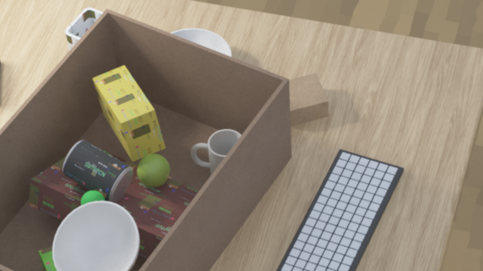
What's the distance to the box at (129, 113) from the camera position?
2.65 m
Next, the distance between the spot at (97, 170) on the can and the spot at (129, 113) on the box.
0.13 m
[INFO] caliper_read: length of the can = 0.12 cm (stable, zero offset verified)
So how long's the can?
Roughly 0.12 m. The 0.12 cm figure must have the wrong number or unit.
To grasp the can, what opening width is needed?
0.07 m
